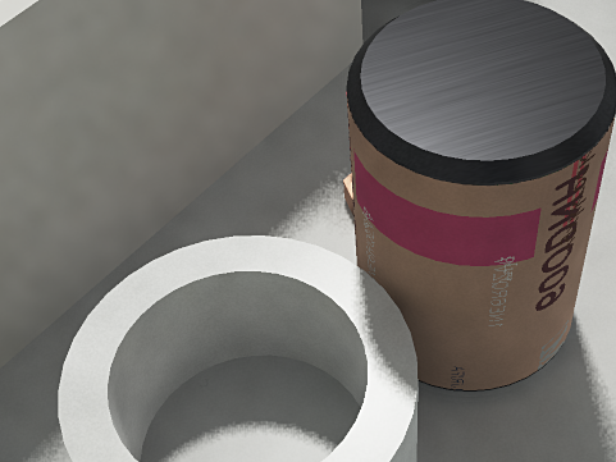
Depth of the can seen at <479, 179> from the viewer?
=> 10.8 inches.
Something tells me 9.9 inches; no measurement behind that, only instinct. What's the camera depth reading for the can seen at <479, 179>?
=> 10.8 inches.
